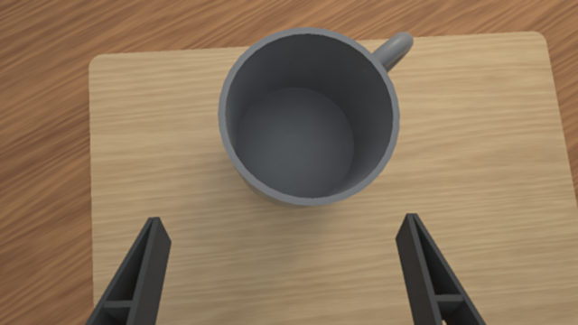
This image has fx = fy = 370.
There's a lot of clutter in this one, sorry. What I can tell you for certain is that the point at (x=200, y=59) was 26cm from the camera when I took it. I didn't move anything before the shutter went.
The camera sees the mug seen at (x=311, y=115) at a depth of 25.6cm.
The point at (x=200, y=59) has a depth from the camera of 26cm.
